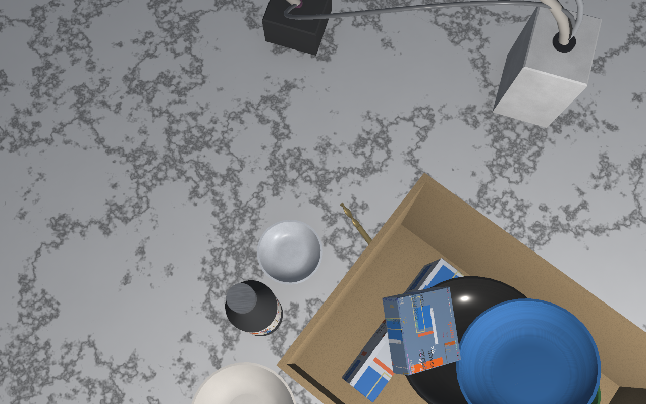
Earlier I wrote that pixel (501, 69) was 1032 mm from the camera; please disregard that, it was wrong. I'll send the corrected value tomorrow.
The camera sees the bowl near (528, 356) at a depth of 681 mm.
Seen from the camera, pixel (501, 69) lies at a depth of 954 mm.
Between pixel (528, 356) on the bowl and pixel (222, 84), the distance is 581 mm.
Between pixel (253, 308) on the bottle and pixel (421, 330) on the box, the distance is 178 mm.
